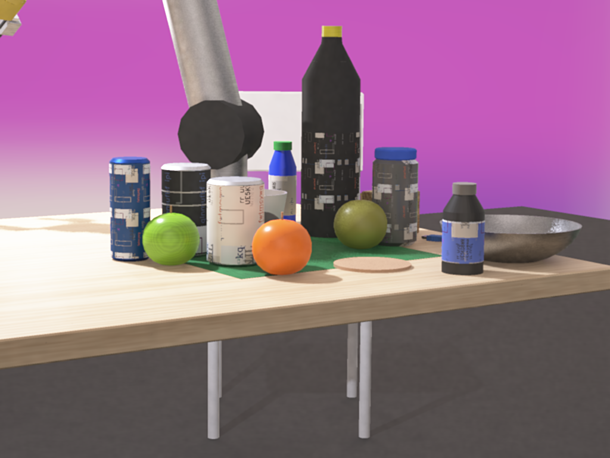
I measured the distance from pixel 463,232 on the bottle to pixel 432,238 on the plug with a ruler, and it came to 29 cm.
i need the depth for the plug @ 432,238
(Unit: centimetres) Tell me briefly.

191 cm.

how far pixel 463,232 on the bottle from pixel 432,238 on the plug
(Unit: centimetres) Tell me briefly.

That's given as 29 cm.

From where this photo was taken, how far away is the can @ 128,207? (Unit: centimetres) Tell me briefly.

That's 169 cm.

